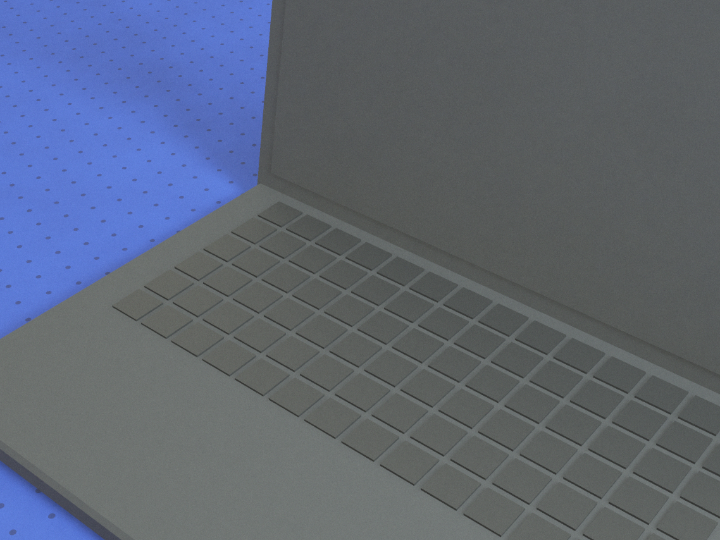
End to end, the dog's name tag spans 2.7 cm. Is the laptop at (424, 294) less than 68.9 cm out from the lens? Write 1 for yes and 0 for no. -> 1
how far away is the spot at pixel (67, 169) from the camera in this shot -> 60.5 cm
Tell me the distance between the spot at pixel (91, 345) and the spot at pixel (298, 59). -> 17.1 cm
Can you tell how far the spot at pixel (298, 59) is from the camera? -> 52.8 cm
